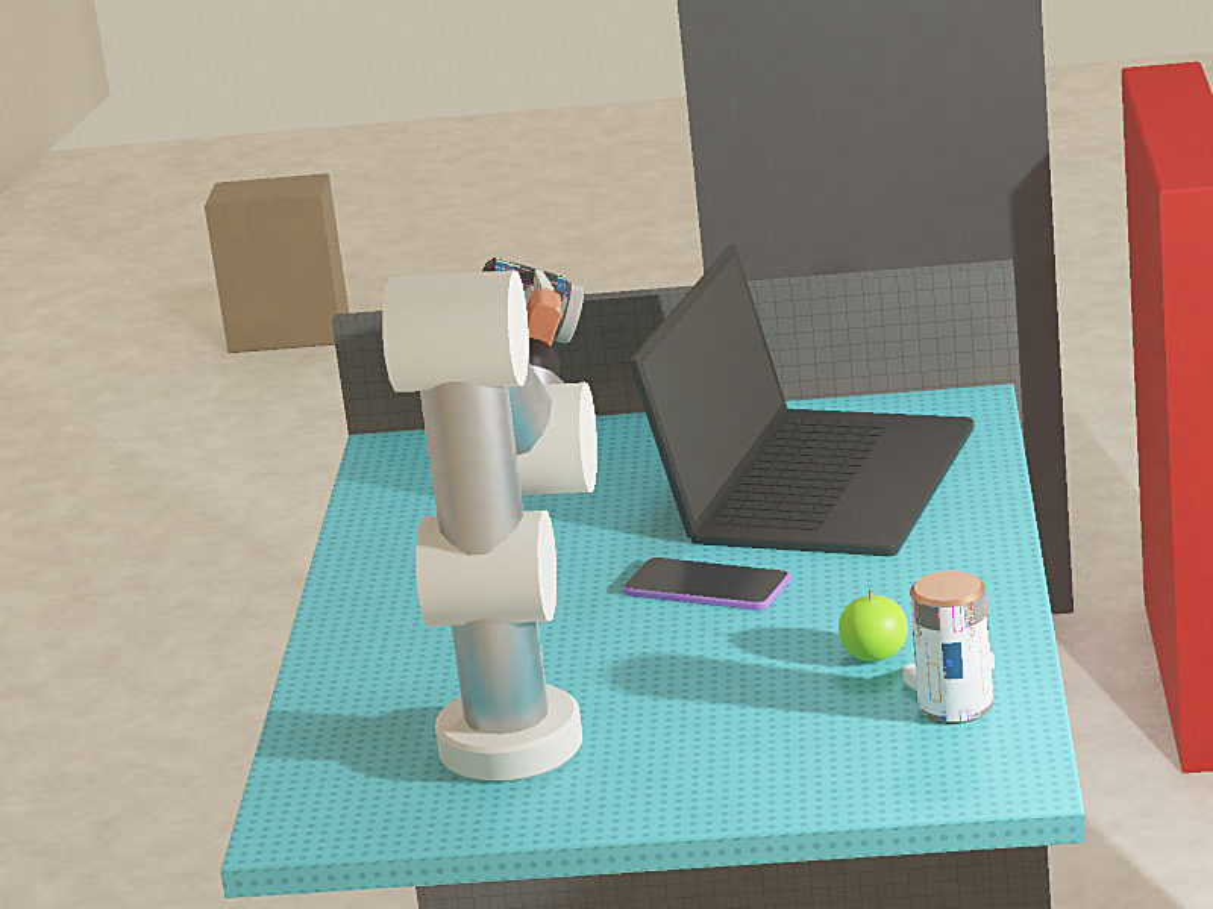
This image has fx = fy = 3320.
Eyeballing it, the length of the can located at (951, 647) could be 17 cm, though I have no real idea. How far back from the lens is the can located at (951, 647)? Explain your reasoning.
Actual span ≈ 13.4 cm
Edges: (946, 571), (956, 724)
Span in the image = sqrt((956 - 946)^2 + (724 - 571)^2) = 153 px
Distance = focal length * actual span / span in the image = 3320 * 13.4 / 153 = 290.8 cm
